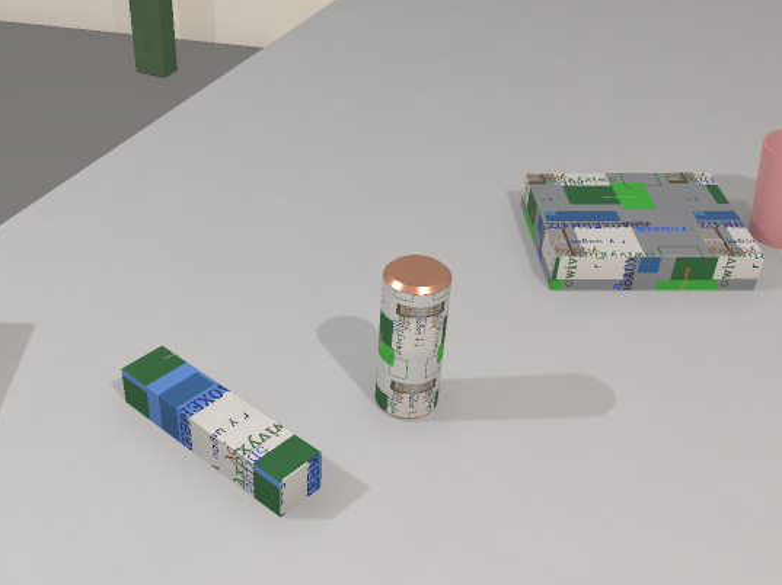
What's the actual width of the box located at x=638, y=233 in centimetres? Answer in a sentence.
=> The width across the box located at x=638, y=233 works out to 20.5cm.
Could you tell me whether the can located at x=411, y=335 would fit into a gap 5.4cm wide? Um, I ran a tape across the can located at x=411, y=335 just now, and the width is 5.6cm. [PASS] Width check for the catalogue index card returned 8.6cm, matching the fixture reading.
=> No
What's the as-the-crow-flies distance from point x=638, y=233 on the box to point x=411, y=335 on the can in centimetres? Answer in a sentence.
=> From point x=638, y=233 on the box to point x=411, y=335 on the can it is 37.4cm.
